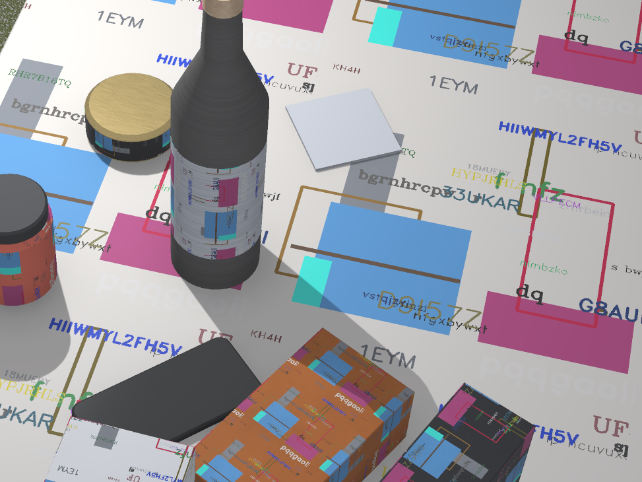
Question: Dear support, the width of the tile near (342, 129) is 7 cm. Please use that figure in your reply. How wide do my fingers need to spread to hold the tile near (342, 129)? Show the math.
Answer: True size ≈ 7.0 cm, as given
There's nothing to calculate: the width is 7.0 cm.
